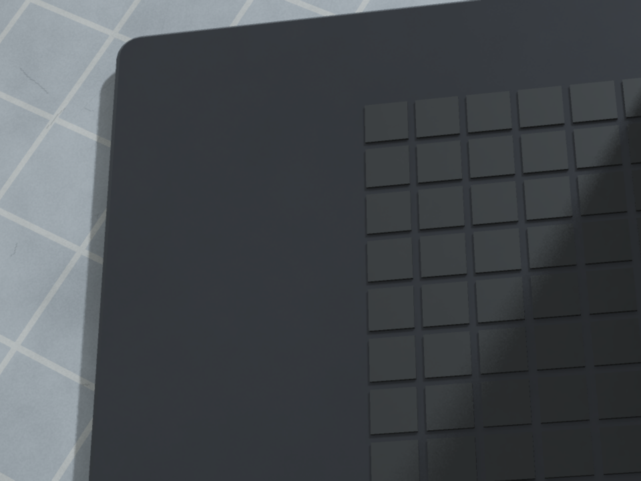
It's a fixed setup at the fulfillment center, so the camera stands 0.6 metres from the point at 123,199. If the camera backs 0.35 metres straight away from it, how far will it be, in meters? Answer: 0.95 metres
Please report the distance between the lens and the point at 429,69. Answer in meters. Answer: Approx. 0.601 metres
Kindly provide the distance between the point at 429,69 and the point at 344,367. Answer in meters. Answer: Approx. 0.122 metres
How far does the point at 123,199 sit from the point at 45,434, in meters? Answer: Approx. 0.092 metres
